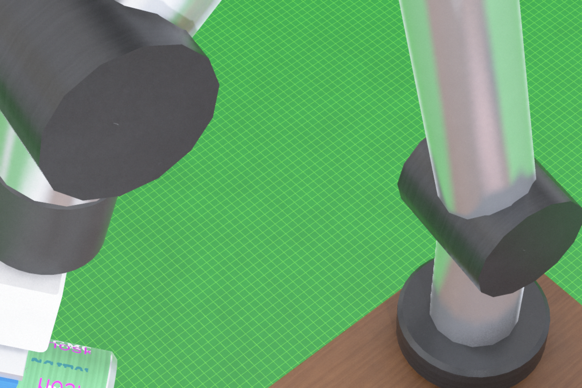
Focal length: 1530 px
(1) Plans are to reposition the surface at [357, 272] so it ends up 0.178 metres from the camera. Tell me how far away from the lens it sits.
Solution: approx. 2.234 metres
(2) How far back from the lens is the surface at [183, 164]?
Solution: approx. 2.366 metres
